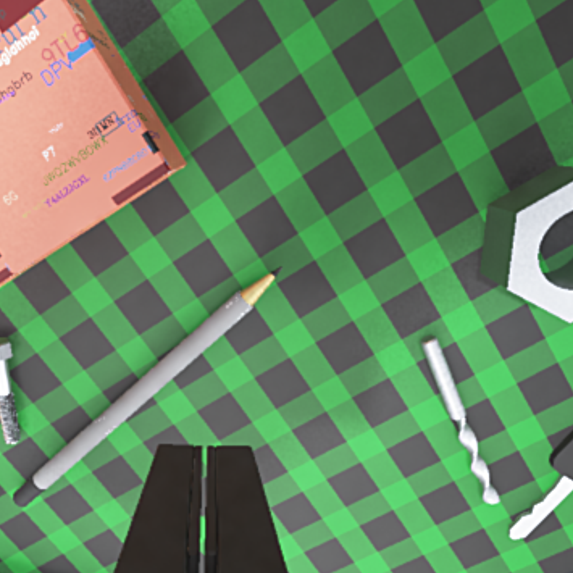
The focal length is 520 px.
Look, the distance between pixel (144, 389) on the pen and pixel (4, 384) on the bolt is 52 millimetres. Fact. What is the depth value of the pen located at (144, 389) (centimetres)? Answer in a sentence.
The camera is 18 centimetres from the pen located at (144, 389).
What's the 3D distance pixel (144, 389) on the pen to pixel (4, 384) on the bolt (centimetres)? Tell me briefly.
Straight line: 5.2 centimetres.
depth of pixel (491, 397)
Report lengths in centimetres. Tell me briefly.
Depth: 19.7 centimetres.
